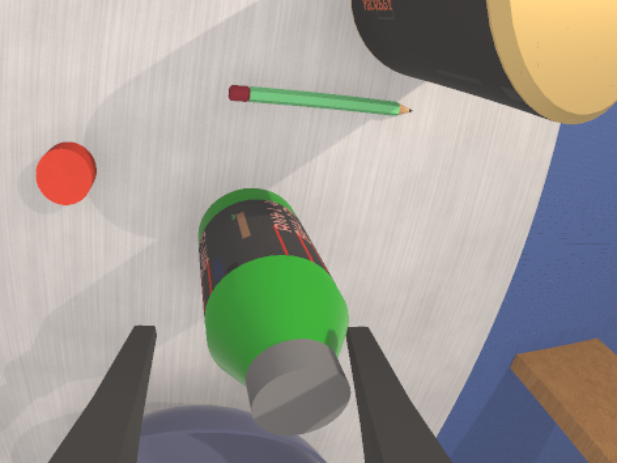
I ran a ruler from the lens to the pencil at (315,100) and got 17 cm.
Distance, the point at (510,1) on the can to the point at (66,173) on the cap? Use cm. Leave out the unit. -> 15
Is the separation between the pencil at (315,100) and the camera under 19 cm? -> yep
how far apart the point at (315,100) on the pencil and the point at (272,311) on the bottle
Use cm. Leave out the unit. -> 9
